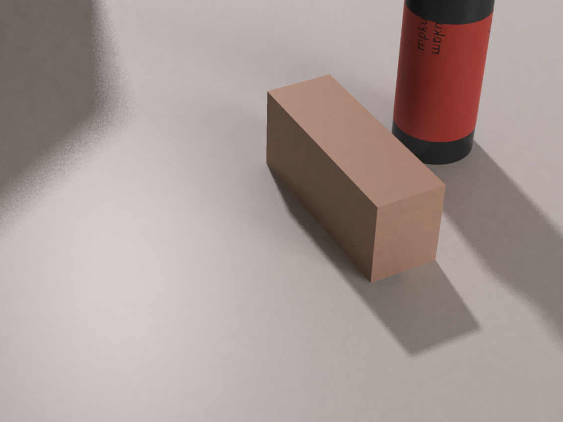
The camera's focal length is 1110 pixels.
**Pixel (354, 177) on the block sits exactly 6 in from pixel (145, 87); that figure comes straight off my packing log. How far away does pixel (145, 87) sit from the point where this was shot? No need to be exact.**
21 in

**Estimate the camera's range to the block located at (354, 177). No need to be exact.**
16 in

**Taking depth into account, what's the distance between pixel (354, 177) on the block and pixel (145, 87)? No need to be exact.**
6 in

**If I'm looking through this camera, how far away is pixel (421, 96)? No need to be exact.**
18 in

